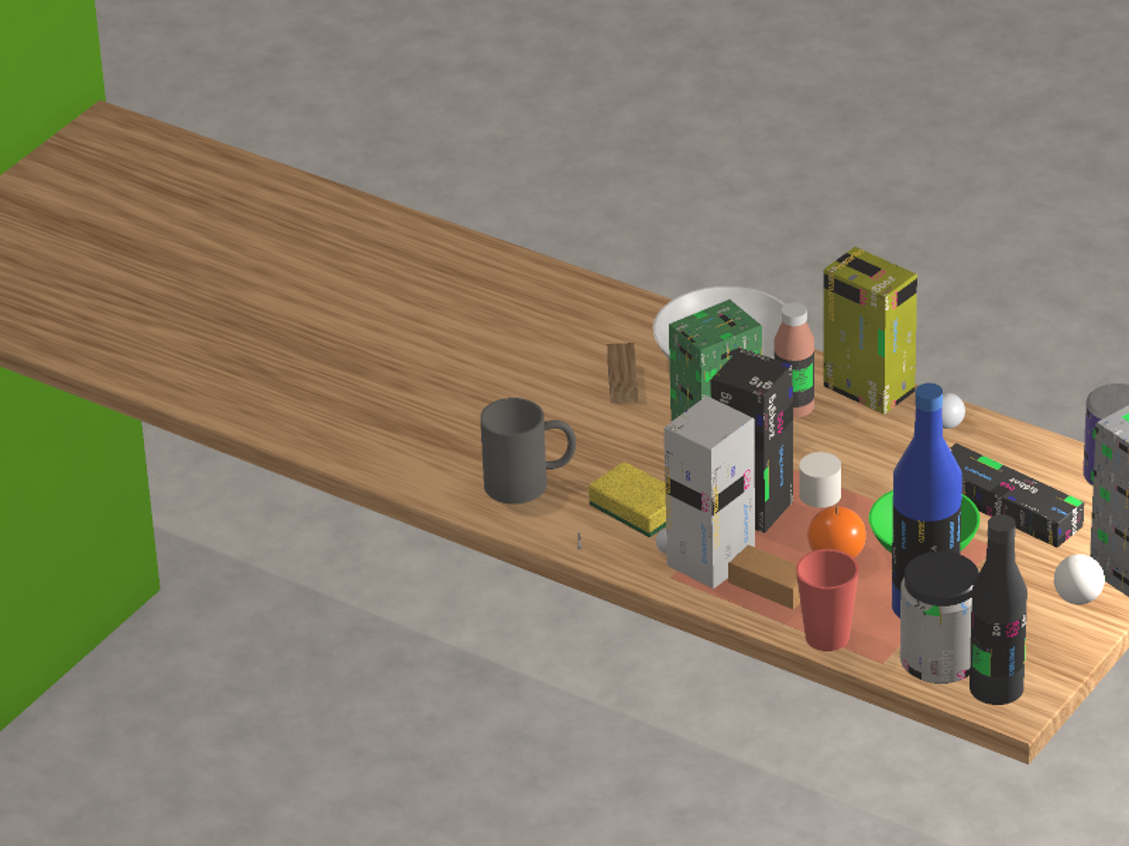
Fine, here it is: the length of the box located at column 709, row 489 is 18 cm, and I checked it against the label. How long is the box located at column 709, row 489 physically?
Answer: 18 cm.
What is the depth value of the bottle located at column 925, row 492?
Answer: About 403 cm.
